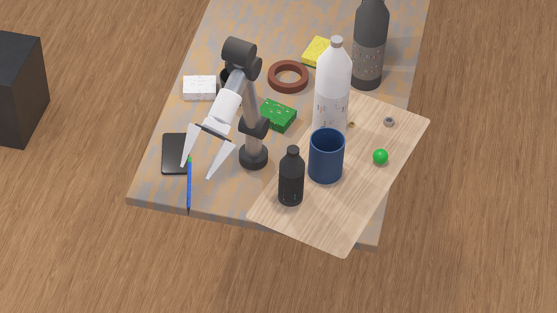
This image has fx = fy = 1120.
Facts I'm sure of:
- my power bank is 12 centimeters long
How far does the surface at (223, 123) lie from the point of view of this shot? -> Roughly 246 centimeters.
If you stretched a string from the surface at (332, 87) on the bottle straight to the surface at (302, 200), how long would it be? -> Estimated: 29 centimeters.
